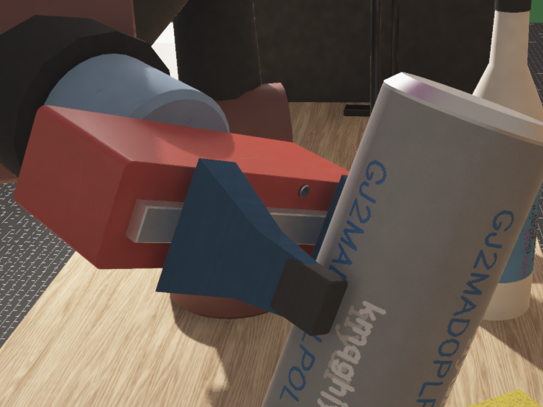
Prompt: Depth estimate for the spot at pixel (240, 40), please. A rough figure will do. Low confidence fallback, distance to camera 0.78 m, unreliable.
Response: Roughly 0.79 m

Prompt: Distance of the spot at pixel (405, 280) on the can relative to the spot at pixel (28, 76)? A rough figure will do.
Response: Roughly 0.18 m

